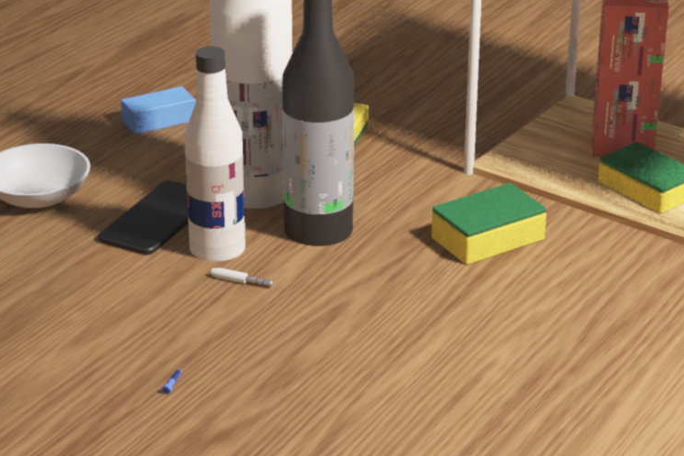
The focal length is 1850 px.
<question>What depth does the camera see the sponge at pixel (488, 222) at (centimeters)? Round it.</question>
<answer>197 cm</answer>
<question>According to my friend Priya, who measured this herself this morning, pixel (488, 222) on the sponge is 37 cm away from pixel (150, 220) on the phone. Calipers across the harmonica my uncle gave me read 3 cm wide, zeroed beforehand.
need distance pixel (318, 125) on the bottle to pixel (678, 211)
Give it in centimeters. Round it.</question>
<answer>42 cm</answer>
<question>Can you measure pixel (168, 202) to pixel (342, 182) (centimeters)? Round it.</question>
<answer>21 cm</answer>
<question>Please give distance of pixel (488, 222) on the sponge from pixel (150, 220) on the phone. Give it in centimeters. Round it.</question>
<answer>37 cm</answer>
